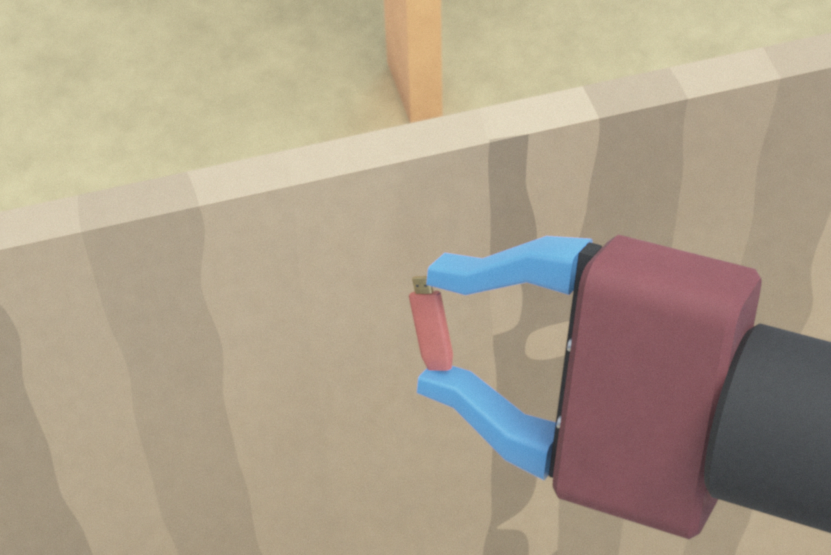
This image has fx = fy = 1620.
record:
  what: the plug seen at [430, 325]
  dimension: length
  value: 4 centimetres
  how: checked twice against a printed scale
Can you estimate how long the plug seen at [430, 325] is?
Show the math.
Real size = 4.0 cm (your figure)
Answer: 4.0 cm
